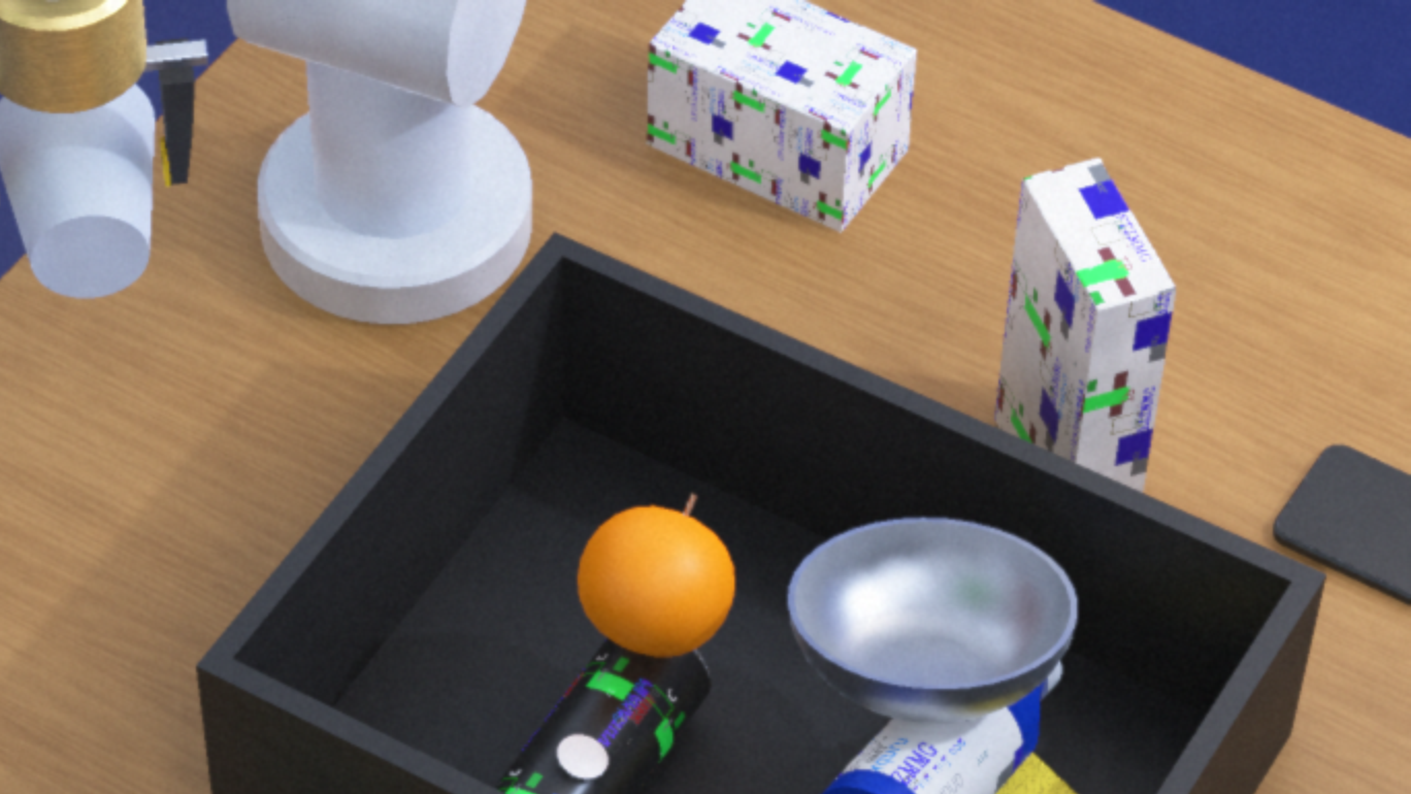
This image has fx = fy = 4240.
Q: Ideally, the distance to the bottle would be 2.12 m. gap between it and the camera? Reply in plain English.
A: Its depth is about 1.82 m.
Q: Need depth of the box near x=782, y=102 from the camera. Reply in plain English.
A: 2.12 m or so.
